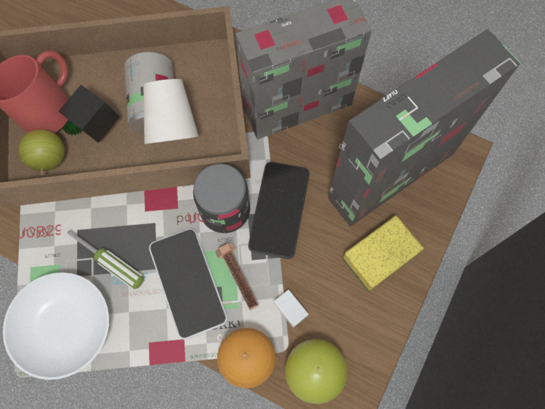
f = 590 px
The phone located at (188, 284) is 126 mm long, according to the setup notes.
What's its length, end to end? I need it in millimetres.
126
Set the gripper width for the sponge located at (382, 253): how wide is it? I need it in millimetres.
52
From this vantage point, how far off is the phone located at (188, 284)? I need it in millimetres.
716
